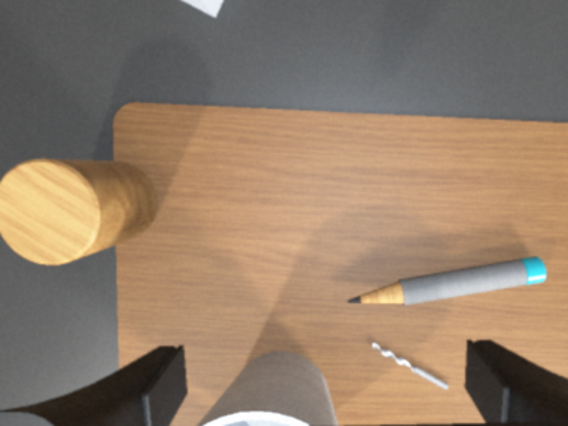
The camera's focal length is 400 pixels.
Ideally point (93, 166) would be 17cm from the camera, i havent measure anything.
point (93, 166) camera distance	20.2cm
